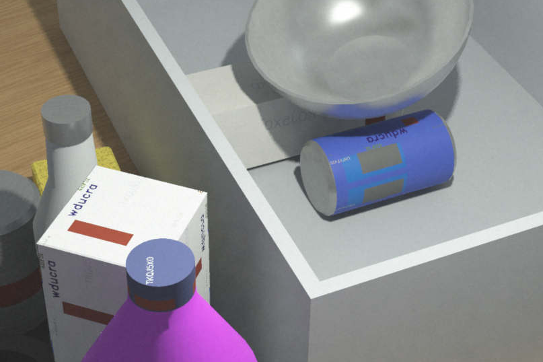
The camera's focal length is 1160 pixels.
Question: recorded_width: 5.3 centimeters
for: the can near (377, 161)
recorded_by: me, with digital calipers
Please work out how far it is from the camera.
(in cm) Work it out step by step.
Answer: Actual size = 5.3 cm, as given
Opposite edges: (368, 125), (389, 198)
Size in the image = √((389 - 368)² + (198 - 125)²) = 76 px
Distance = focal length · actual size / size in the image = 1160 · 5.3 / 76 = 80.9 cm
